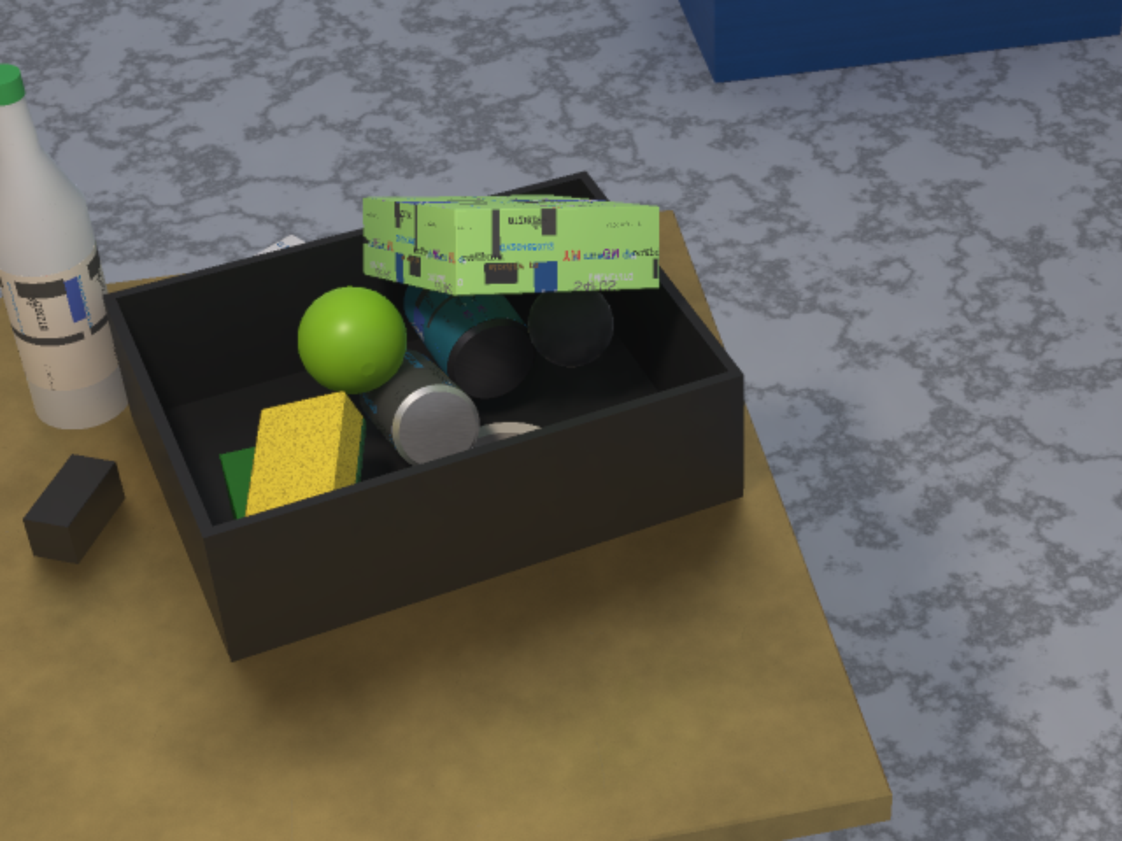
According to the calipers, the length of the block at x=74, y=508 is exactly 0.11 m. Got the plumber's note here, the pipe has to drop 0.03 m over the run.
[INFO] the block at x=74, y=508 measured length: 0.11 m
